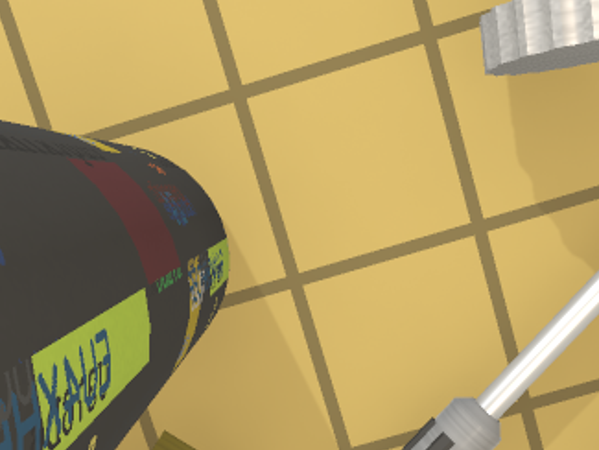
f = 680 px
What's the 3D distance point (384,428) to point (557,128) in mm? 83 millimeters
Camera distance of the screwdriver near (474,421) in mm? 150 millimeters
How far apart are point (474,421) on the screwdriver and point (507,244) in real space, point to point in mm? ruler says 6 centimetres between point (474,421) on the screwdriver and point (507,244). 60 millimeters
